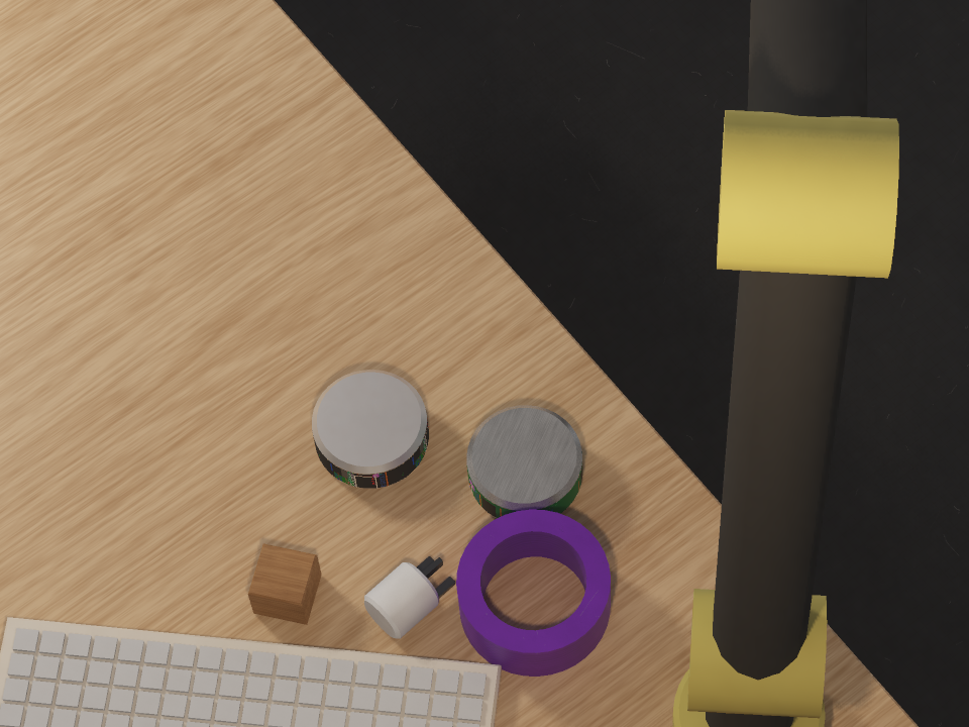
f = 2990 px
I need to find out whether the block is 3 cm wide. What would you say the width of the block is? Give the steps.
Distance from the camera ~ 214.0 cm
Edges: (254, 577), (316, 590)
Size in pixels = sqrt((316 - 254)**2 + (590 - 577)**2) = 63 px
True size = distance from the camera * size in pixels / focal length = 214.0 * 63 / 2990 = 4.5 cm
